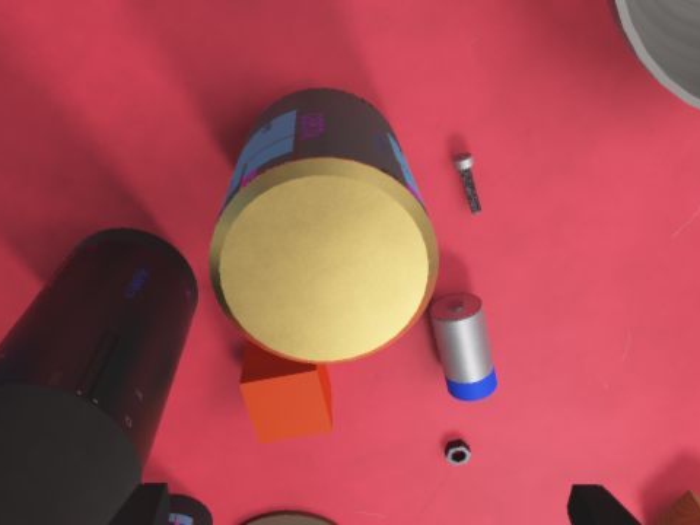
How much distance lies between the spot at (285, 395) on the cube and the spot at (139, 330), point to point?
Roughly 9 cm
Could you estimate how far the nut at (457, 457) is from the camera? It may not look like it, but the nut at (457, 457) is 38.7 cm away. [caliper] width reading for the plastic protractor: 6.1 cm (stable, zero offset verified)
38.7 cm
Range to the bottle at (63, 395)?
Roughly 20.5 cm
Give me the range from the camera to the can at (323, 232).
Roughly 20.3 cm
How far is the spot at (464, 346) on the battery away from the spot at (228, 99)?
Roughly 16.1 cm
